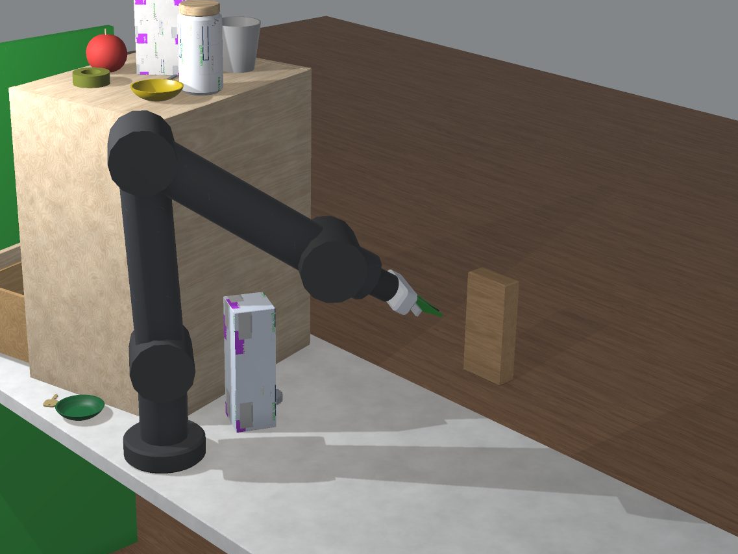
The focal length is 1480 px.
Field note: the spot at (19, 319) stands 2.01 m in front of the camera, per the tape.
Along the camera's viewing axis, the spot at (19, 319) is 2.01 m out.
